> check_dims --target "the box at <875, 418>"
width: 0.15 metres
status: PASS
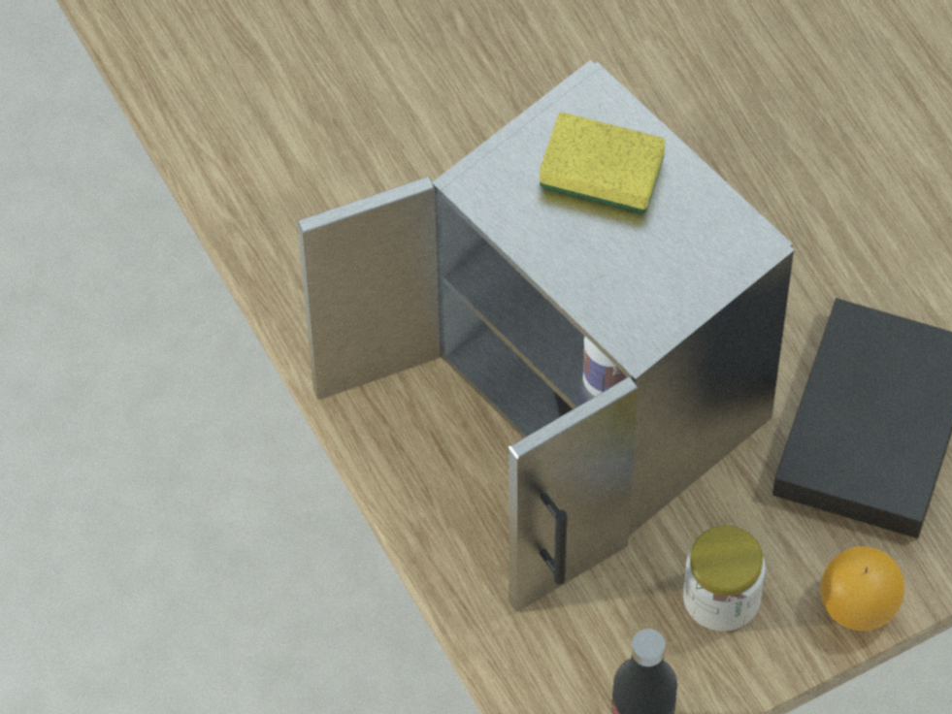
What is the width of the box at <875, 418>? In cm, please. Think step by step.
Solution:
Real size = 15.0 cm (from the question)
So the width is 15.0 cm.
